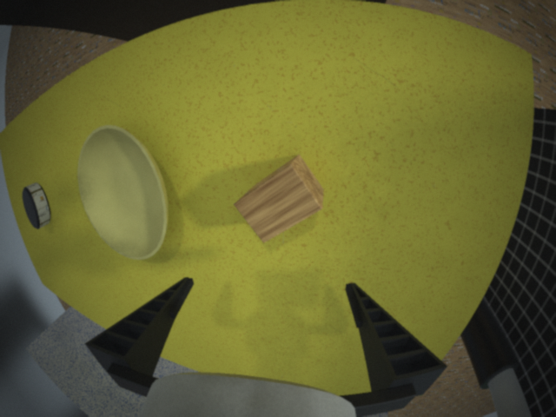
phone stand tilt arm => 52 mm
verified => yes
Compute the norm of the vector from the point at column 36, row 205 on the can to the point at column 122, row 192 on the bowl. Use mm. 255
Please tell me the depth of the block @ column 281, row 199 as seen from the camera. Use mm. 139
